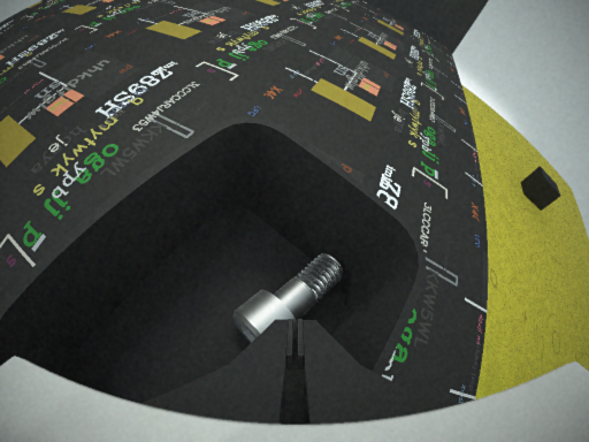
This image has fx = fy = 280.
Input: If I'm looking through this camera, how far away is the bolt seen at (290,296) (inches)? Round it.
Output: It's 5 inches away.
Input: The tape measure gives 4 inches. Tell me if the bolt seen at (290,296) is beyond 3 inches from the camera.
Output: yes
